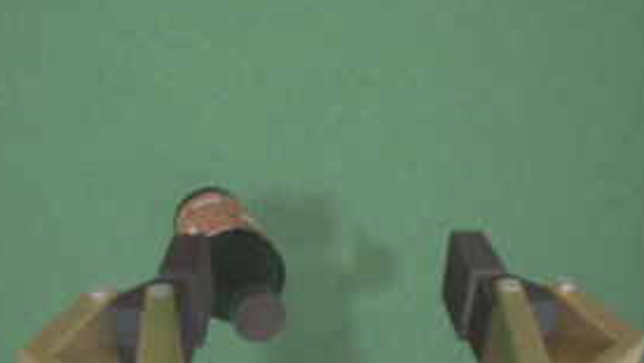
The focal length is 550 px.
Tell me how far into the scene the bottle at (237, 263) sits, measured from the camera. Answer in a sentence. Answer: The distance between the lens and the bottle at (237, 263) is 30.9 cm.
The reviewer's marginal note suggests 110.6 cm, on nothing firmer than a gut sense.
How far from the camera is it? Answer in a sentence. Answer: Measured from the camera, the bottle at (237, 263) is 30.9 cm away.
